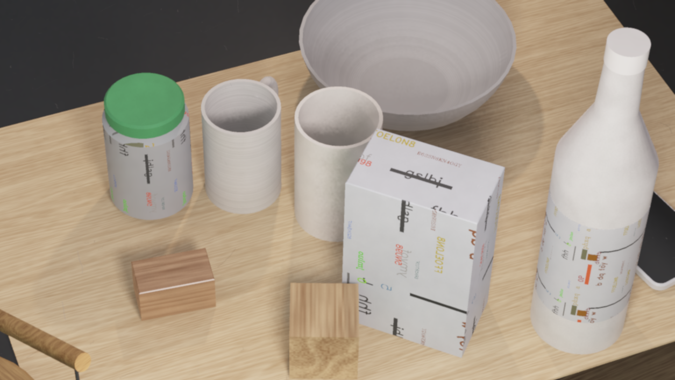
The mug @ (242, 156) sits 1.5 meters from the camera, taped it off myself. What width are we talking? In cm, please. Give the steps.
Distance = 150.0 cm (your figure)
Edge pixels: (203, 147), (281, 143)
Apparent span = sqrt((281 - 203)^2 + (147 - 143)^2) = 78 px
Focal length ≈ 1780 px
True span = distance * apparent span / focal length = 150.0 * 78 / 1780 = 6.6 cm
